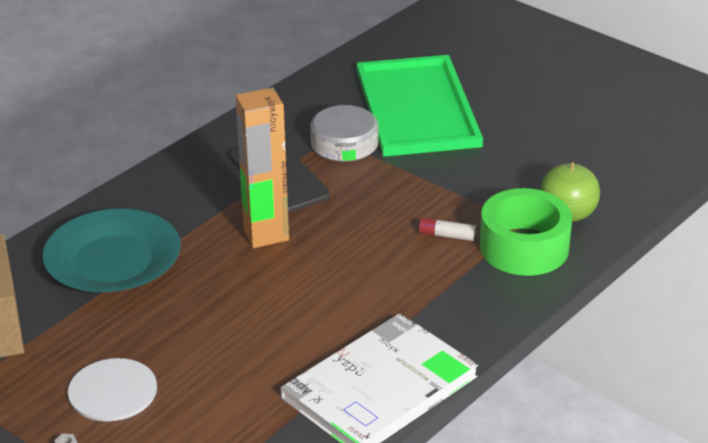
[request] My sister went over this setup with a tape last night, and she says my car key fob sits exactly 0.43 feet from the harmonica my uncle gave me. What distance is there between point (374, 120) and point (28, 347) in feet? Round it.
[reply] Roughly 2 feet in a straight line.
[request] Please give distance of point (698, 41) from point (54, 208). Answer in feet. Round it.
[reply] The distance is about 5 feet.
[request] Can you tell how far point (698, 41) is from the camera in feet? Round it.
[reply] It's 7 feet away.
